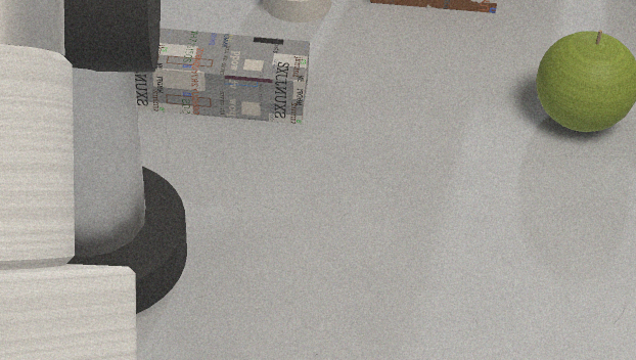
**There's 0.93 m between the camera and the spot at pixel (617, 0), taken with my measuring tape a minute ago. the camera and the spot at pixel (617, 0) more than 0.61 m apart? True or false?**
True

